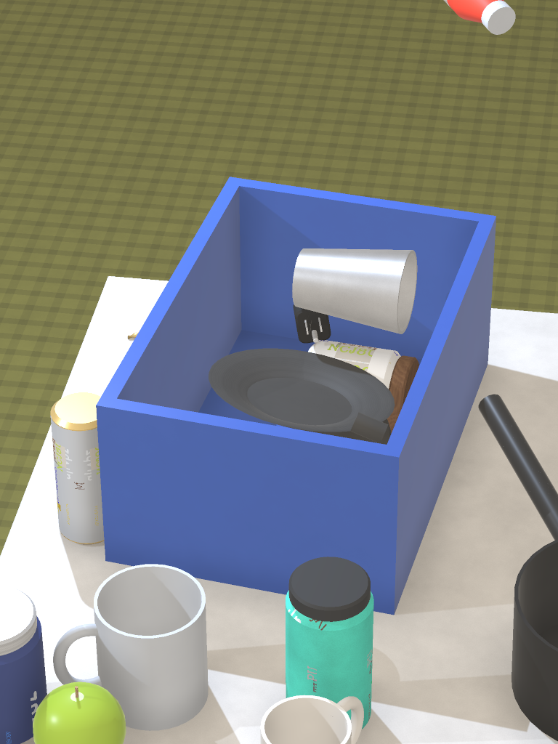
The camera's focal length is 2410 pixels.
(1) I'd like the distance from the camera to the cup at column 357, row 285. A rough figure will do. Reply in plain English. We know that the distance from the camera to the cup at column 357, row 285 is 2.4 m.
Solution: The z-distance from the camera to the cup at column 357, row 285 is 2.4 m.
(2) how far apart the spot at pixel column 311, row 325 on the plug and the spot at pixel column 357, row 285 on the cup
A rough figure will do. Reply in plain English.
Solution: The distance from the spot at pixel column 311, row 325 on the plug to the spot at pixel column 357, row 285 on the cup is 0.1 m.
